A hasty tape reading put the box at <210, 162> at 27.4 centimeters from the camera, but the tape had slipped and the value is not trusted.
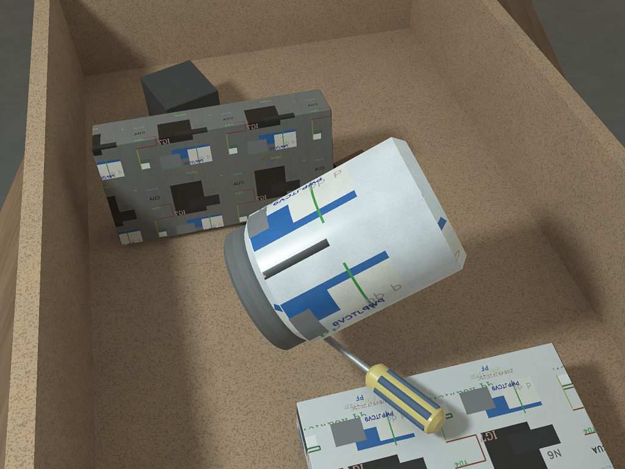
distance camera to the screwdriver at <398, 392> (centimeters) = 38.5
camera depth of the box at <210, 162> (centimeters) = 51.7
